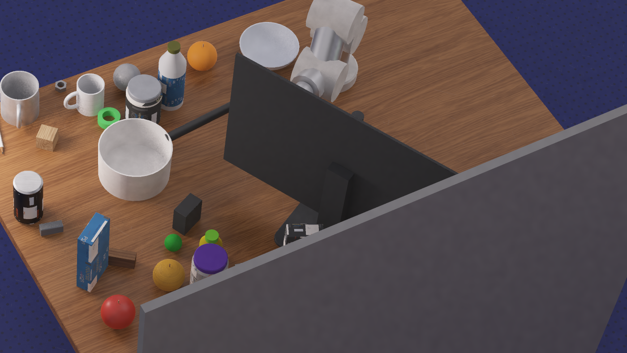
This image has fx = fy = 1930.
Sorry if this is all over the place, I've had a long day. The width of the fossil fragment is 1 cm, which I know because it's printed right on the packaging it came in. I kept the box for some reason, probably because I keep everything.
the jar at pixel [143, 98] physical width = 8 cm
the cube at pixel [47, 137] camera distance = 446 cm
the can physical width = 6 cm
